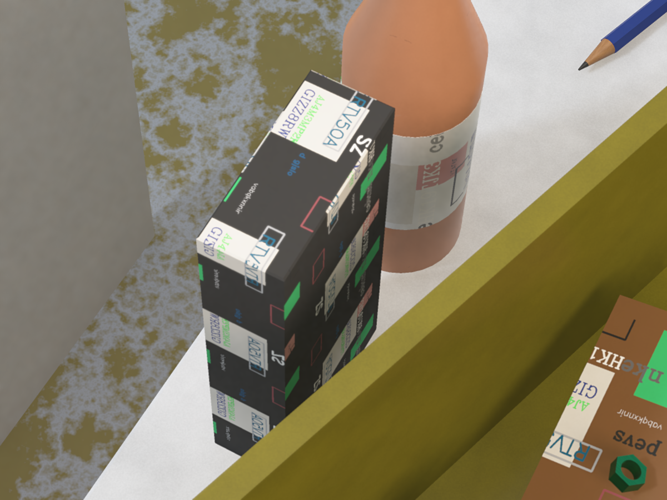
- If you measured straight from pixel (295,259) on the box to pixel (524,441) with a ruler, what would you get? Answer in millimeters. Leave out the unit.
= 205
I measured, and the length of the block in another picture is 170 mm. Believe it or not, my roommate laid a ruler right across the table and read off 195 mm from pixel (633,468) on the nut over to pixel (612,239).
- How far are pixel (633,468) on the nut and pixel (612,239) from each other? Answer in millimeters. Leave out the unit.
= 195
